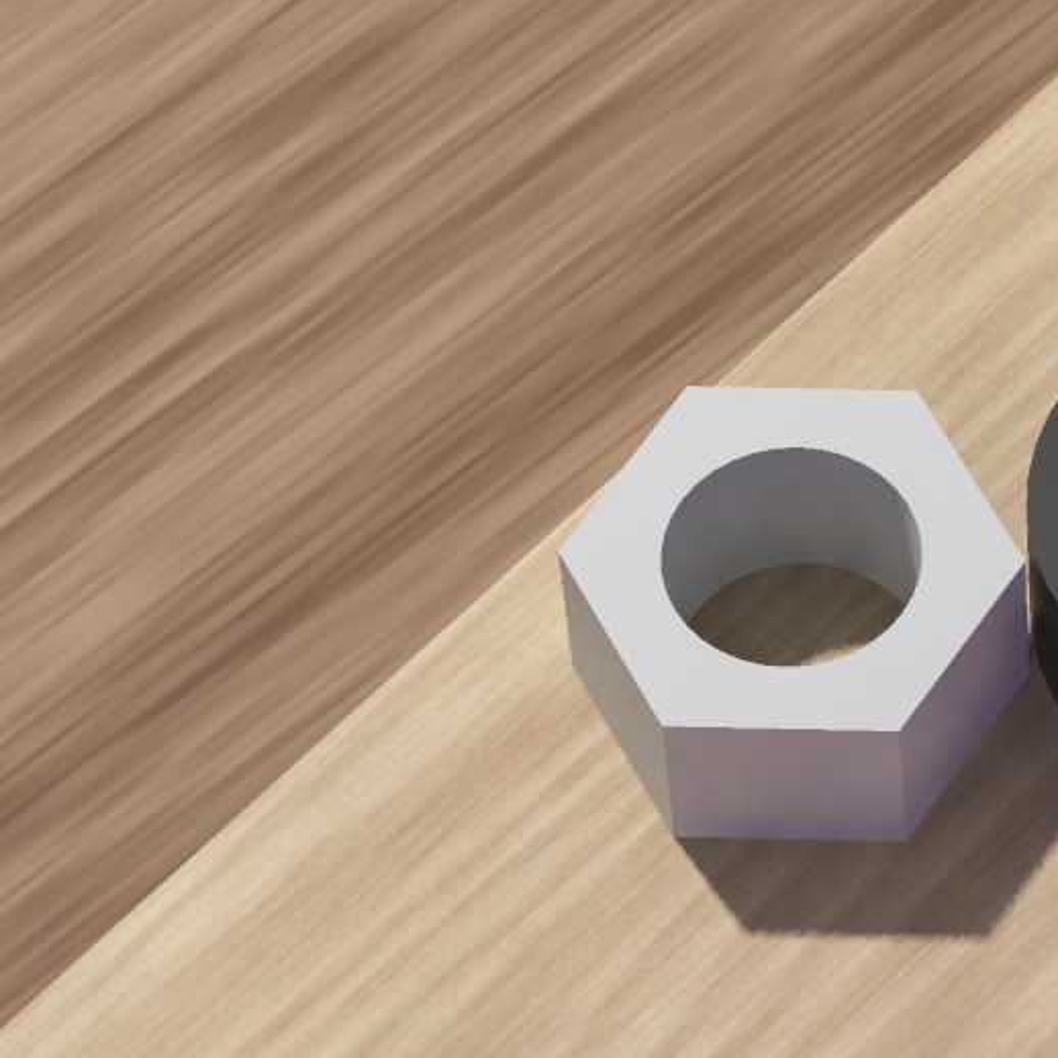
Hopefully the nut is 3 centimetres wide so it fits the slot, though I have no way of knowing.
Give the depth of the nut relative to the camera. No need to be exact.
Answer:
approximately 78 centimetres
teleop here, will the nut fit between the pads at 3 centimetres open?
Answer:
no
